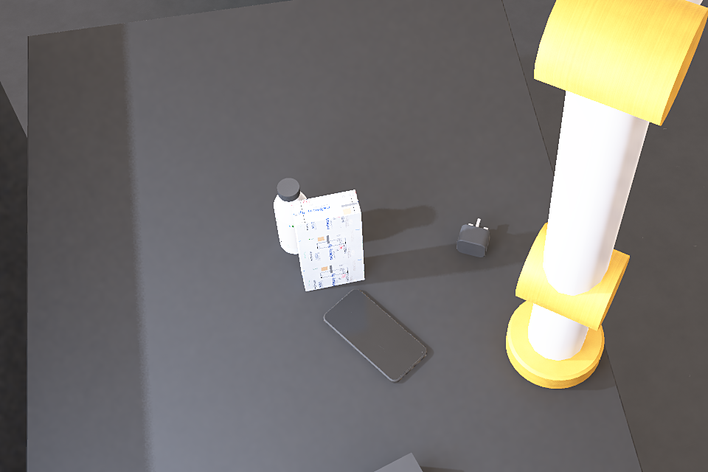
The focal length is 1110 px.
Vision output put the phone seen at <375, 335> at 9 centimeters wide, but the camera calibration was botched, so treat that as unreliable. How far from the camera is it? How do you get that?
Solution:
True size ≈ 6.7 cm
Edge pixels: (359, 352), (391, 317)
Apparent size = sqrt((391 - 359)^2 + (352 - 317)^2) = 47 px
Depth = focal length * true size / apparent size = 1110 * 6.7 / 47 = 158.2 cm
